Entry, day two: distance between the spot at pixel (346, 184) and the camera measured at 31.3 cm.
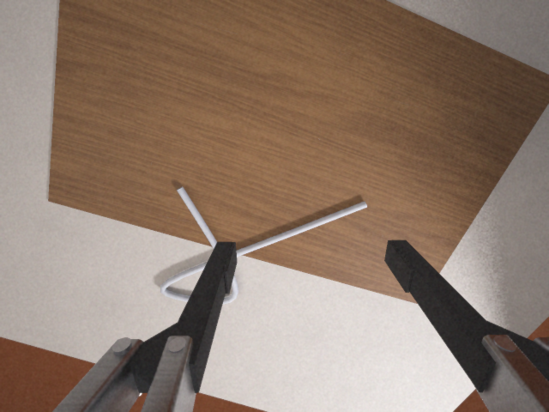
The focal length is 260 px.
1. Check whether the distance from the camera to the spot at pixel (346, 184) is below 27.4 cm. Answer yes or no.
no
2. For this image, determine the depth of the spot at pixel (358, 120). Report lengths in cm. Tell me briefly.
Depth: 28.8 cm.
